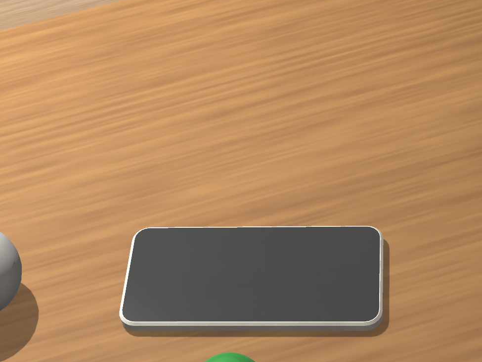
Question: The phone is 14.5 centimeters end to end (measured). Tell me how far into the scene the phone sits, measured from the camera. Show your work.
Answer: True span ~ 14.5 cm, as given
Opposite edges: (125, 278), (382, 278)
Span in pixels = 382 - 125 = 257 px
Focal length ~ 1280 px
Depth = focal length * true span / span in pixels = 1280 * 14.5 / 257 = 72.2 cm
